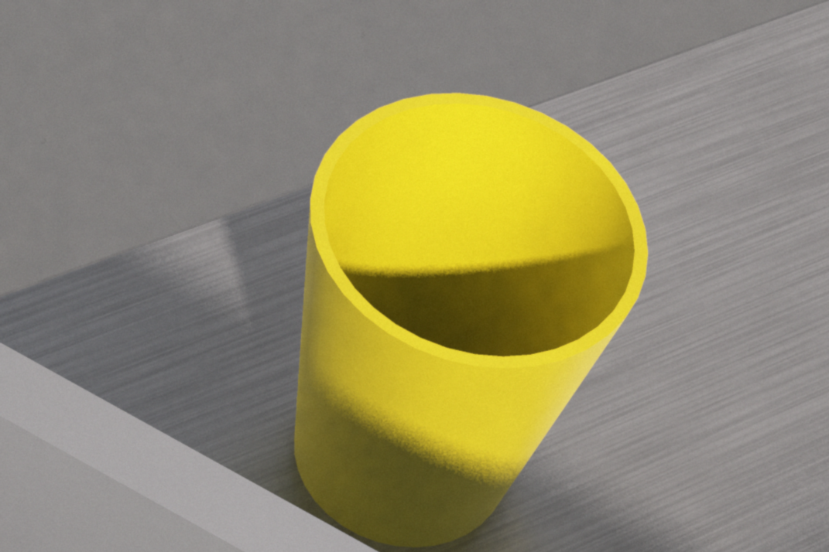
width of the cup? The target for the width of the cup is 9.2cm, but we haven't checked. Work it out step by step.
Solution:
Depth ≈ 64.1 cm
Edge pixels: (302, 311), (615, 332)
Span in the image = √((615 − 302)² + (332 − 311)²) = 314 px
Focal length ≈ 2970 px
Actual span = depth × span in the image ÷ focal length = 64.1 × 314 ÷ 2970 = 6.8 cm
